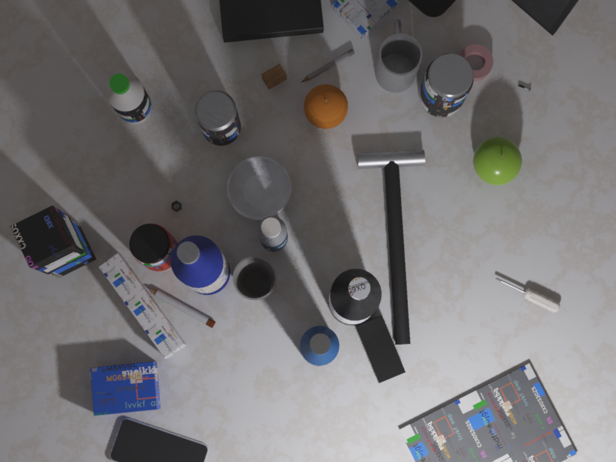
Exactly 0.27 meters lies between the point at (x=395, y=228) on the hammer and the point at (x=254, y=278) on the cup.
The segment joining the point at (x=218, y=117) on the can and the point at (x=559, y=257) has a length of 0.67 meters.
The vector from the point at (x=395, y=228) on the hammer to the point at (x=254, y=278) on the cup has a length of 0.27 meters.
